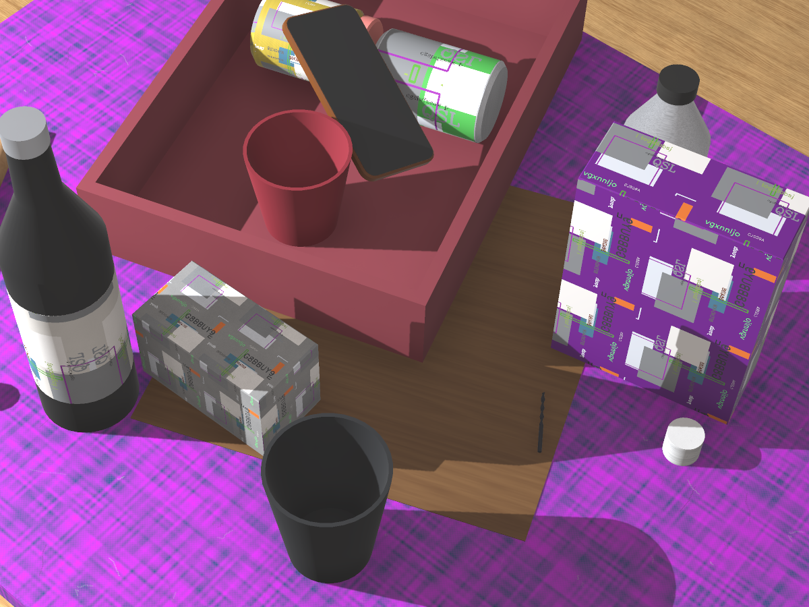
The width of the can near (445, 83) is 0.073 m.
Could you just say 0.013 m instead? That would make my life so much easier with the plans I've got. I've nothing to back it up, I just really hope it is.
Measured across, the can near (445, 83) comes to 0.073 m.
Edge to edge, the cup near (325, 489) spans 0.085 m.
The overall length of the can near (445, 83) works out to 0.102 m.
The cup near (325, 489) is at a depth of 1.137 m.
